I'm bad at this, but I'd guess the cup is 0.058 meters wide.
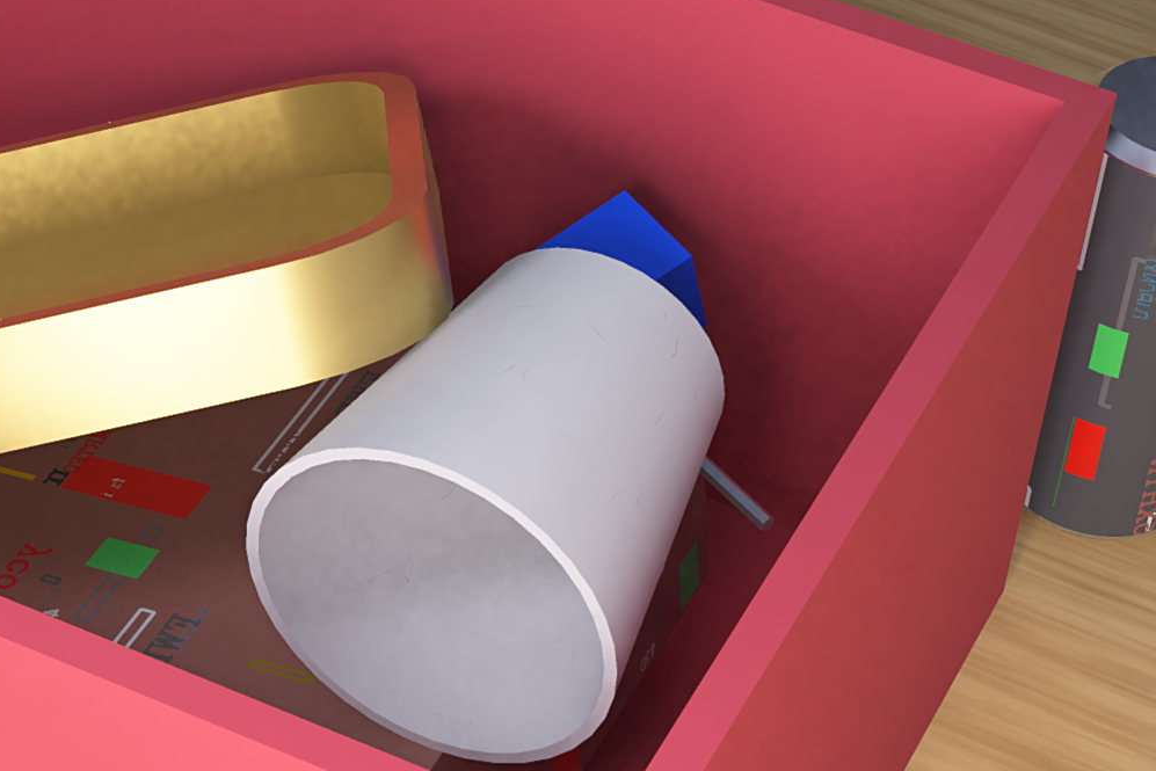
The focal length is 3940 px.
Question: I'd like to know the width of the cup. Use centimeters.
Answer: 8.1 cm

